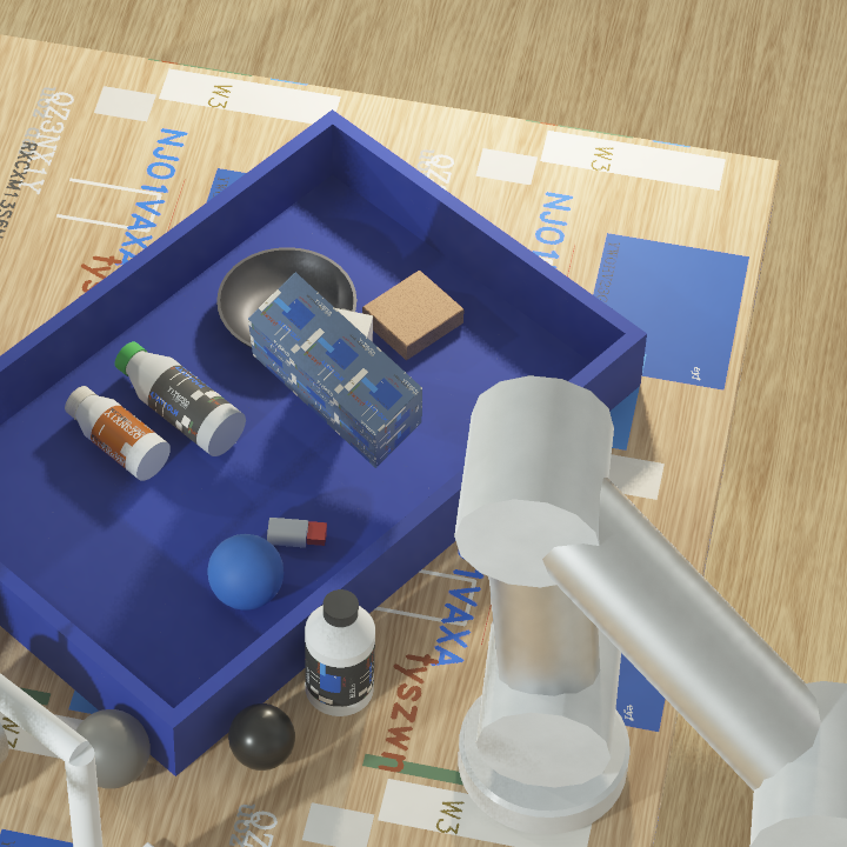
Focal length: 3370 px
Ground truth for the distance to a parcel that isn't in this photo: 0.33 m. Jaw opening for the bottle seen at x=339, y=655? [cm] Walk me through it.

Depth ≈ 284.2 cm
Edges: (305, 652), (374, 652)
Size in pixels = 374 - 305 = 69 px
Actual size = depth * size in pixels / focal length = 284.2 * 69 / 3370 = 5.8 cm
